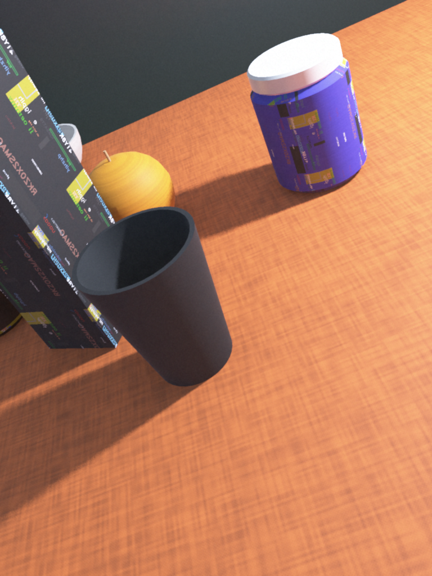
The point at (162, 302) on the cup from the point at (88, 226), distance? 12.1 cm
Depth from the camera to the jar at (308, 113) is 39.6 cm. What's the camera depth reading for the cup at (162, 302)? 28.2 cm
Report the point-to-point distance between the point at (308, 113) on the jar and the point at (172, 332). 20.7 cm
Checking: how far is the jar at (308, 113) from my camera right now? 39.6 cm
